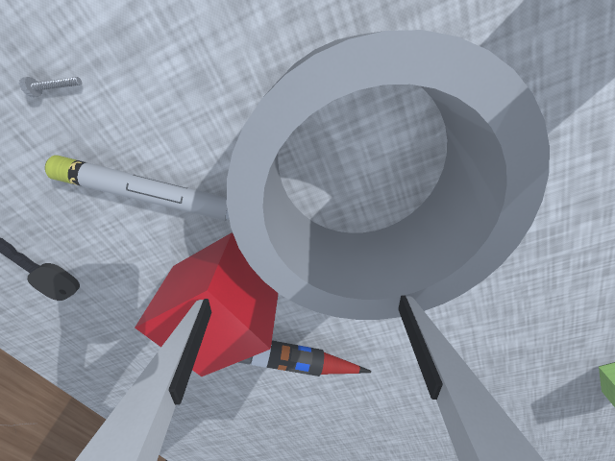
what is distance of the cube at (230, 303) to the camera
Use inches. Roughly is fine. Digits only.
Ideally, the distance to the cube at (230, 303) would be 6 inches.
5
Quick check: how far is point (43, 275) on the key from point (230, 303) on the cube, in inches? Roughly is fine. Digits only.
5
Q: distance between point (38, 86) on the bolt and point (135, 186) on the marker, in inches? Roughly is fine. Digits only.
2
